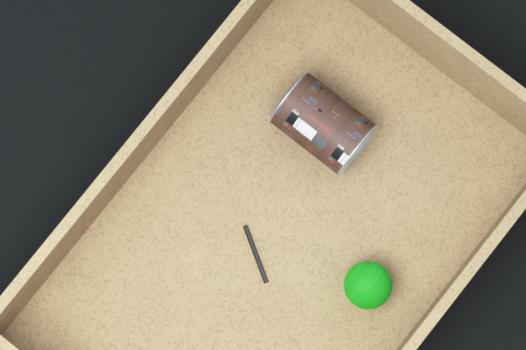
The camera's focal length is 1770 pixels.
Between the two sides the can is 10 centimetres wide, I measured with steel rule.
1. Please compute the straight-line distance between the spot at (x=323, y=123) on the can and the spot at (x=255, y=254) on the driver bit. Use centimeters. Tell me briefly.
It comes to 24cm.
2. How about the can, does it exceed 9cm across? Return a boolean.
True
